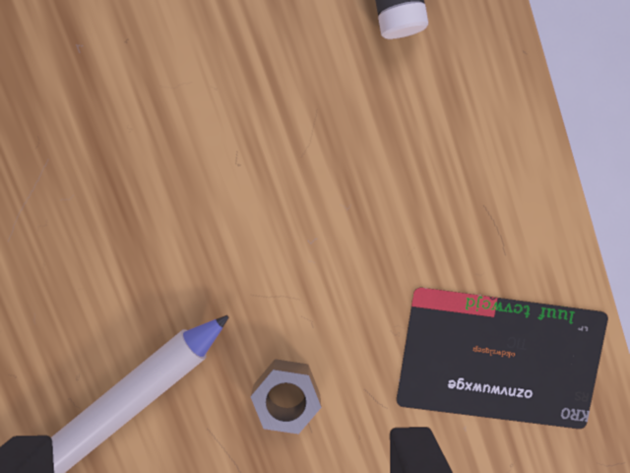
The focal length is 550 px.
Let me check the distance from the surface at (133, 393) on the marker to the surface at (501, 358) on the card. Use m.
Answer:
0.157 m.
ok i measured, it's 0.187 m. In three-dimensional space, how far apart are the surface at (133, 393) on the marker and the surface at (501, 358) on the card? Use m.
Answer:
0.187 m.
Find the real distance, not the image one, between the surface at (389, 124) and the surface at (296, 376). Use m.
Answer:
0.132 m.
